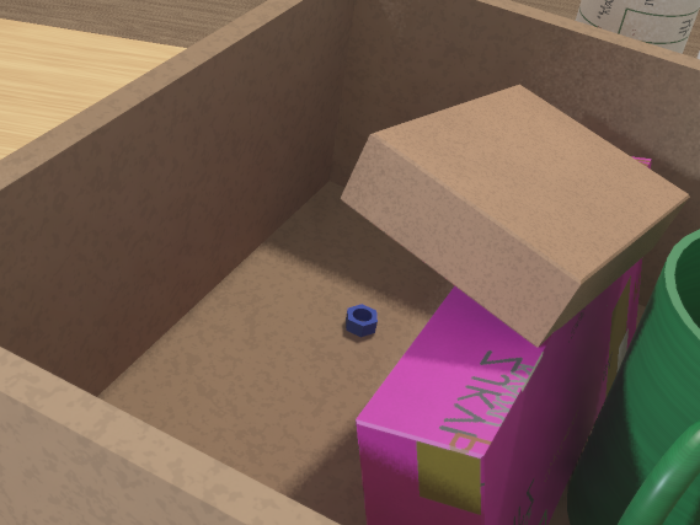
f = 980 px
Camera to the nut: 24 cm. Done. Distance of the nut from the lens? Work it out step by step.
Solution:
Distance = 24.0 cm (given)
So the depth is 24.0 cm.
